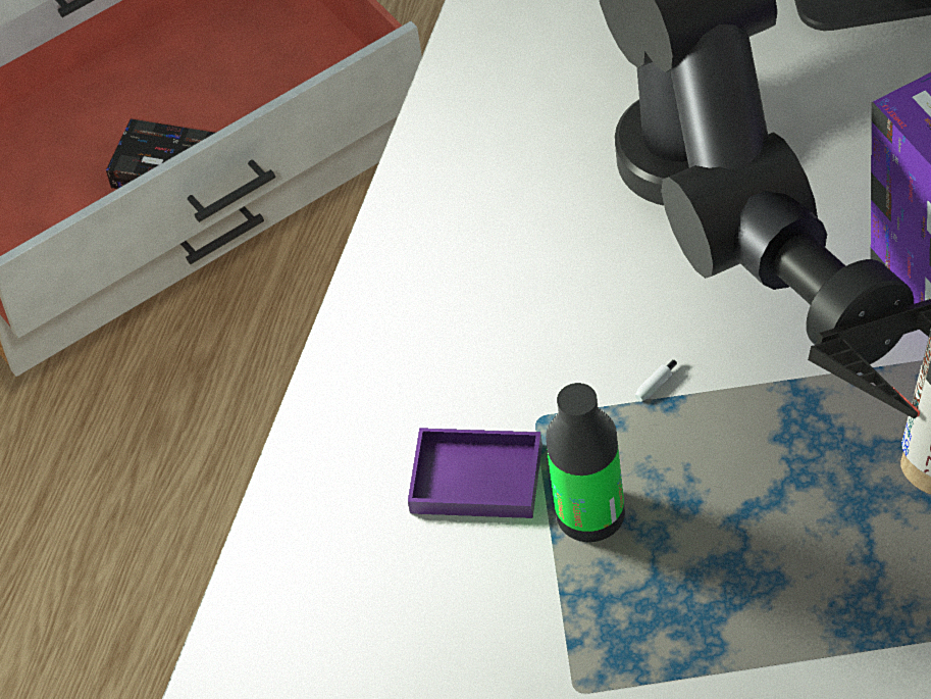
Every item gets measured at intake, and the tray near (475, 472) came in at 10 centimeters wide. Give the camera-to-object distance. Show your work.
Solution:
Physical span = 10.0 cm, as given
Edges: (412, 470), (537, 475)
Span in the image = √((537 - 412)² + (475 - 470)²) = 125 px
Focal length ≈ 3040 px
Depth = focal length · physical span / span in the image = 3040 · 10.0 / 125 = 243.2 cm
